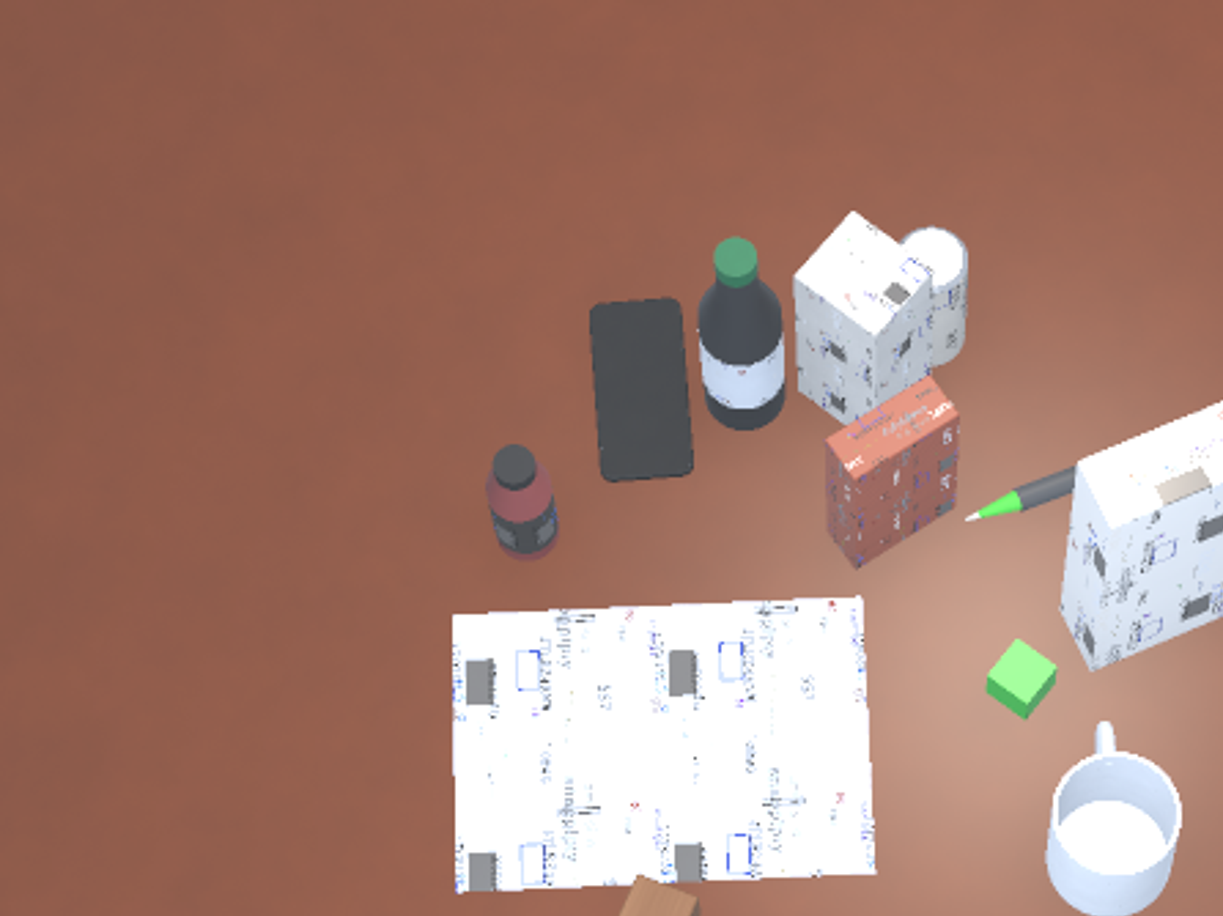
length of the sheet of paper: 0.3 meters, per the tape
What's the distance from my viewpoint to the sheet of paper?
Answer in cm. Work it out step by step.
Real size = 30.0 cm (from the question)
Edges: (455, 753), (866, 735)
Size in pixels = √((866 - 455)² + (753 - 735)²) = 411 px
Focal length ≈ 4200 px
Distance from the camera = focal length · real size / size in pixels = 4200 · 30.0 / 411 = 306.6 cm
